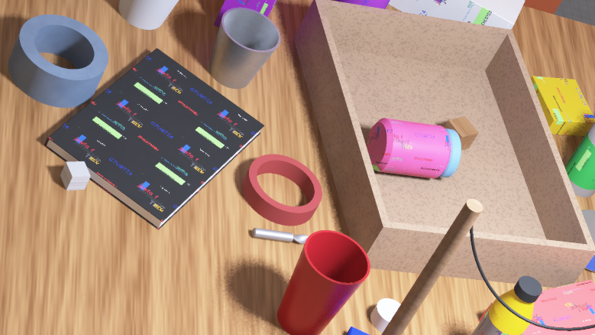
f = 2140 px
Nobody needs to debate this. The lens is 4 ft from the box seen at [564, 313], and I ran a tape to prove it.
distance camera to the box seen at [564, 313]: 4 ft
